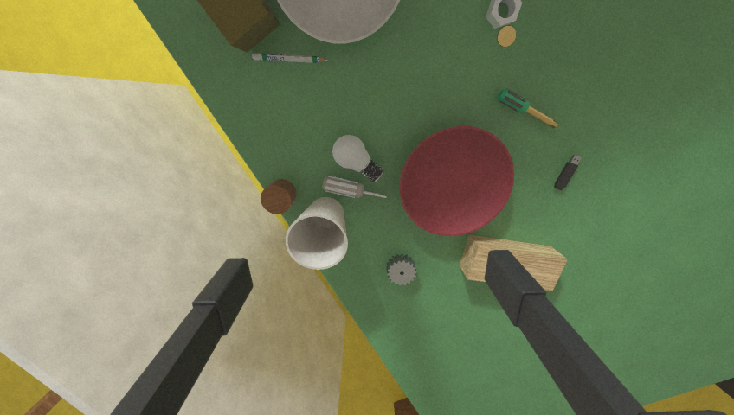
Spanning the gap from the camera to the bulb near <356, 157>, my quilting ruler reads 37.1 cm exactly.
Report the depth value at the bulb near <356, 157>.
37.1 cm
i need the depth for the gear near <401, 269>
45.7 cm
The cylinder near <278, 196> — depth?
39.7 cm
